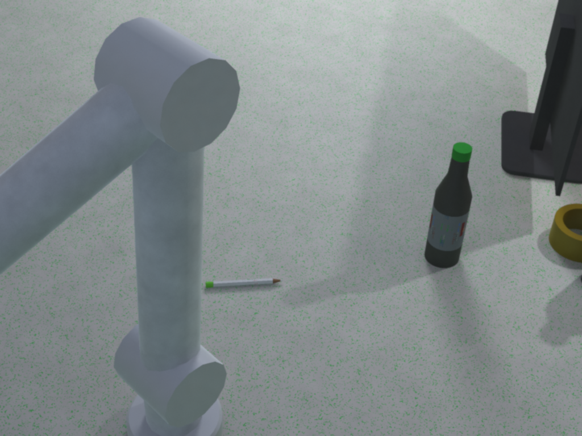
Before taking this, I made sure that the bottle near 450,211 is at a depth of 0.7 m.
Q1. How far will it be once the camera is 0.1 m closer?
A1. Going by the figure you gave, it's 0.6 m.

